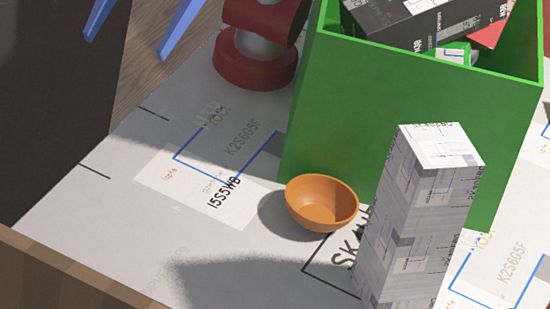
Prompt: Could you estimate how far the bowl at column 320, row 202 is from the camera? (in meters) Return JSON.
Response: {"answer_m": 1.86}

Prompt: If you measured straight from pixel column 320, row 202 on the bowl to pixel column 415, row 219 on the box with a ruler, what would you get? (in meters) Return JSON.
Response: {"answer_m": 0.24}

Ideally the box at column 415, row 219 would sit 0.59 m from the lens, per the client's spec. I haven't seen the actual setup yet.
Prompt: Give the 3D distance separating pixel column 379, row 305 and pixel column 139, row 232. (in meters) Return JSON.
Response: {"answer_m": 0.28}

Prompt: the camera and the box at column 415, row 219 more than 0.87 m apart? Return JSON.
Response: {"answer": true}

